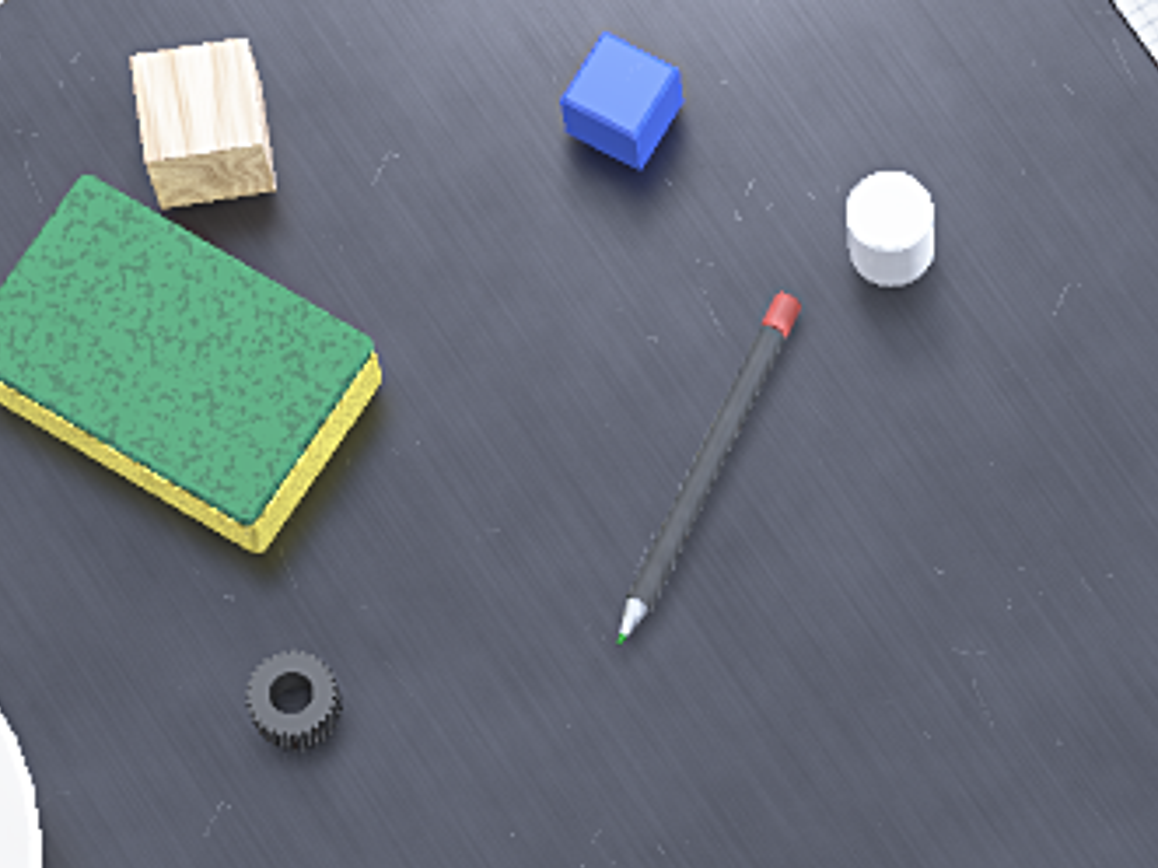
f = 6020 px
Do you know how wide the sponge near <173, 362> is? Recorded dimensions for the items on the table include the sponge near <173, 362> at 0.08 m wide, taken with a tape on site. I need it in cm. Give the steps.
Physical span = 8.0 cm, as given
Answer: 8.0 cm
